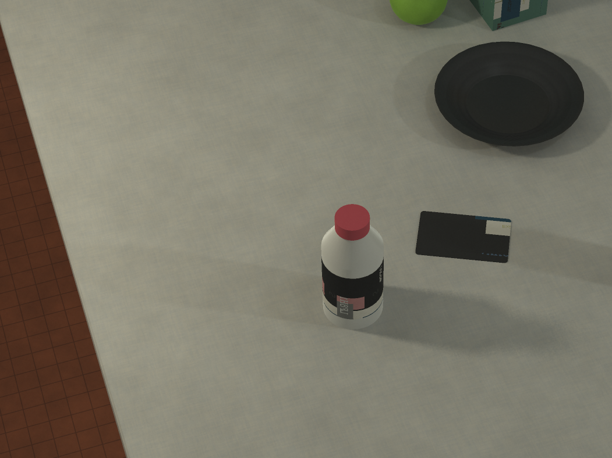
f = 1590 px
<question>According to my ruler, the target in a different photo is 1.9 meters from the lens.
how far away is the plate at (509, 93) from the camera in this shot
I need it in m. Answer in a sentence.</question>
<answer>Along the camera's viewing axis, the plate at (509, 93) is 1.61 meters out.</answer>
